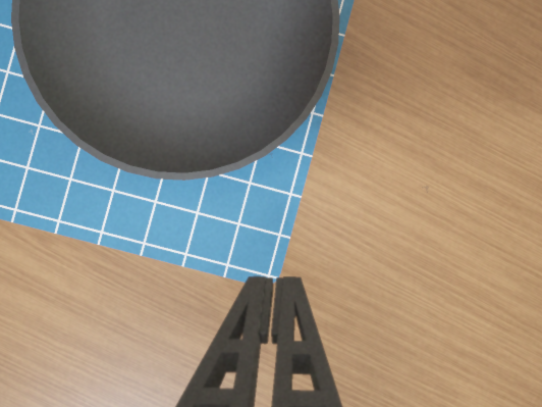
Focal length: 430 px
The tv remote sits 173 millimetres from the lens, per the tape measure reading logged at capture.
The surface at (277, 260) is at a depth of 204 millimetres.
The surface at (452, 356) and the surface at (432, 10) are 167 millimetres apart.
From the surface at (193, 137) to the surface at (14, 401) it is 145 millimetres.
